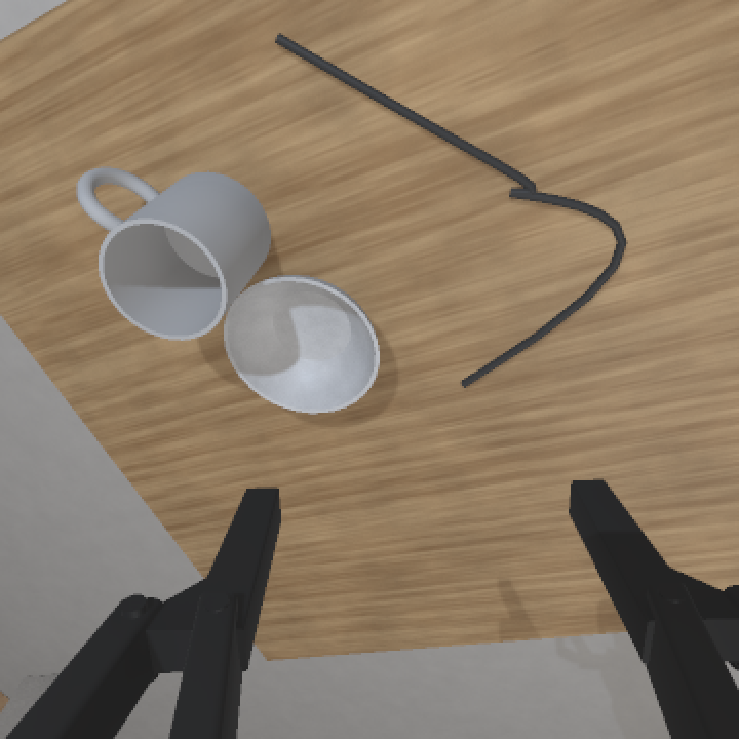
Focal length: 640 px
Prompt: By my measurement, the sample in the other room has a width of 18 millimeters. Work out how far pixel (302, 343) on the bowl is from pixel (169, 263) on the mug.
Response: My estimate is 109 millimeters.

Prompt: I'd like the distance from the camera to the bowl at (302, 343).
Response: Depth: 475 millimeters.

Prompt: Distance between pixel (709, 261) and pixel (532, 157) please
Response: Looks like 127 millimeters.

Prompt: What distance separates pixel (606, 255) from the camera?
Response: Maybe 400 millimeters.

